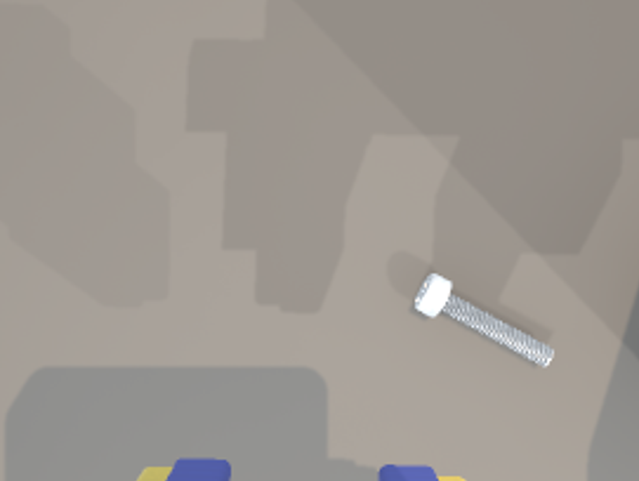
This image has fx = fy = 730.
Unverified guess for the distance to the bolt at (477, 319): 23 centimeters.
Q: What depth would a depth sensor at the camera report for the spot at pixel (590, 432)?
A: About 18.2 centimeters
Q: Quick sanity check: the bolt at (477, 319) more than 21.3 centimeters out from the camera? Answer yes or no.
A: No
